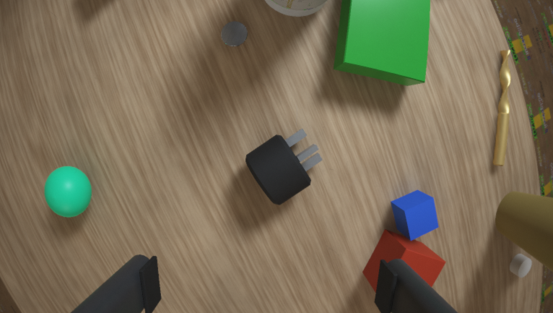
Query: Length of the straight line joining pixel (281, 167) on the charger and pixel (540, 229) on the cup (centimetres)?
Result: About 23.3 centimeters.
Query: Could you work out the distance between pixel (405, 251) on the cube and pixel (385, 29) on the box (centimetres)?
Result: About 16.5 centimeters.
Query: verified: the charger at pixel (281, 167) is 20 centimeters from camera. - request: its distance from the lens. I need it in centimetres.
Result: 20 centimeters.
